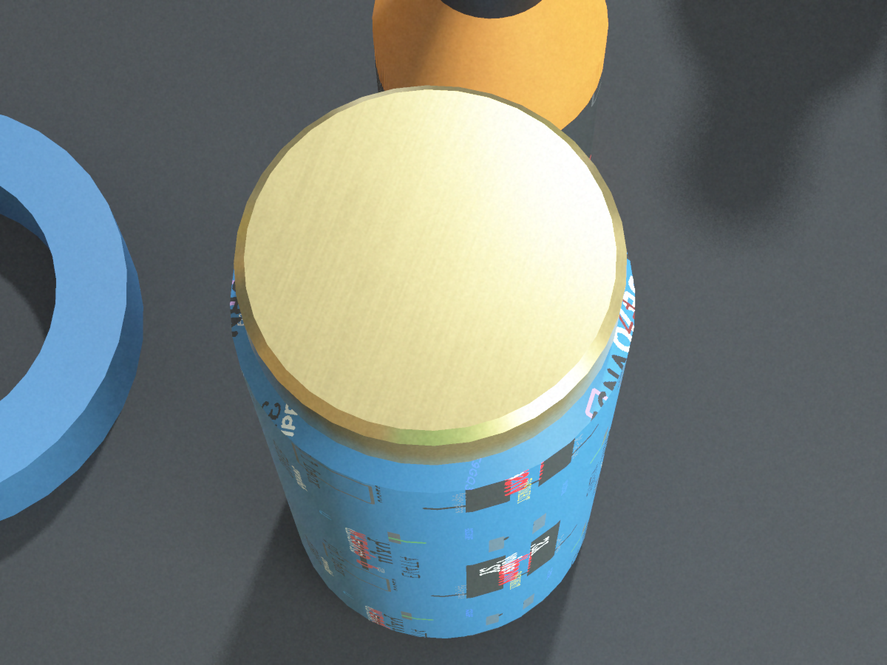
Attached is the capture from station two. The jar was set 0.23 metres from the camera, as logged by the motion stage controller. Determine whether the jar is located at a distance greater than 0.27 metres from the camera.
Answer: No.
